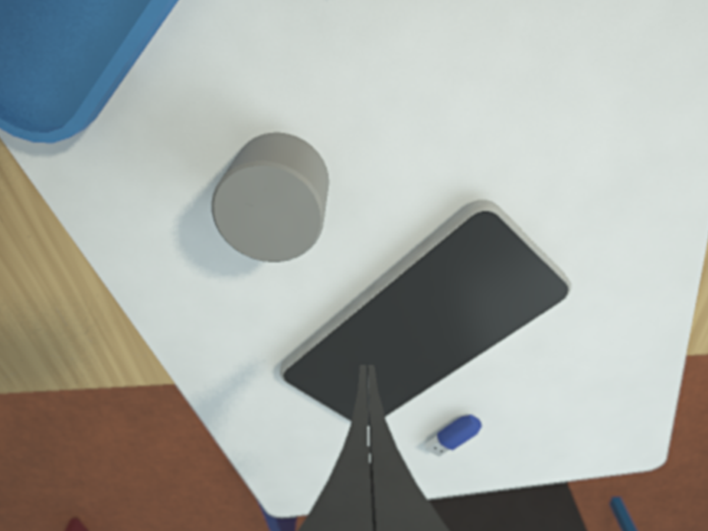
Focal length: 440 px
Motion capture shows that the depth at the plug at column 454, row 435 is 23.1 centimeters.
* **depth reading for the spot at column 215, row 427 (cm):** 24.3
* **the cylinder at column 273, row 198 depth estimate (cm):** 13.4
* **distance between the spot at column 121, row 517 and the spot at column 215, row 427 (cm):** 175.2
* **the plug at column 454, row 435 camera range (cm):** 23.1
